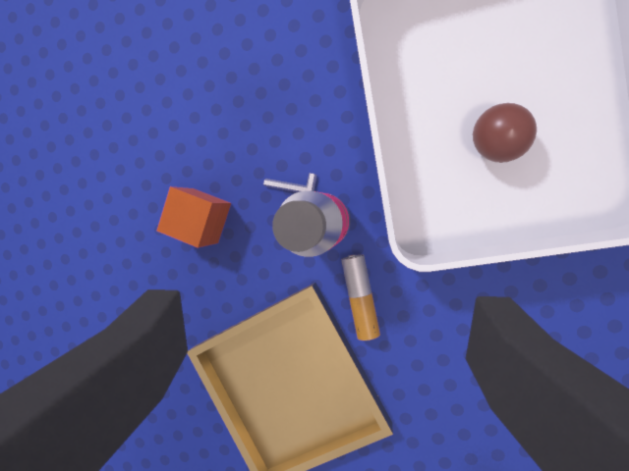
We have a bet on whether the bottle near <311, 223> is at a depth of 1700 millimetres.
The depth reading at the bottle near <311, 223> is 226 millimetres.
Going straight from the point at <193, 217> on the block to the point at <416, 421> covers 242 millimetres.
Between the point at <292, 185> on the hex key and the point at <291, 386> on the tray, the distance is 169 millimetres.
